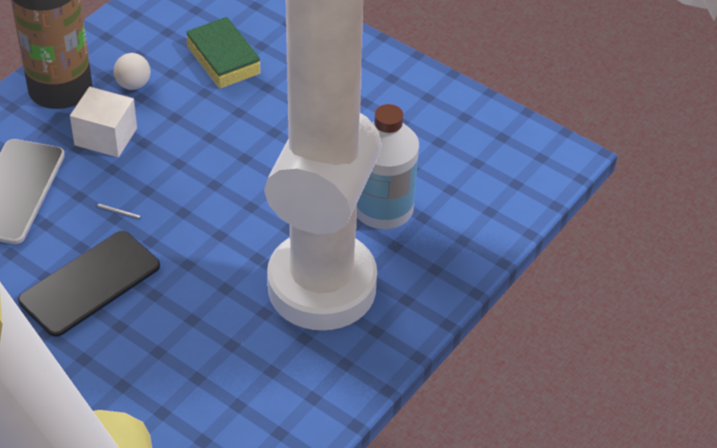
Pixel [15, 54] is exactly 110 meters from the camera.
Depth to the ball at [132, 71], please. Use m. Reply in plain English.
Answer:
It's 1.76 meters away.
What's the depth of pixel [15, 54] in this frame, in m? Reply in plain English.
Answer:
I think there's been a mix-up: it looks like 2.94 meters, not 110 meters.
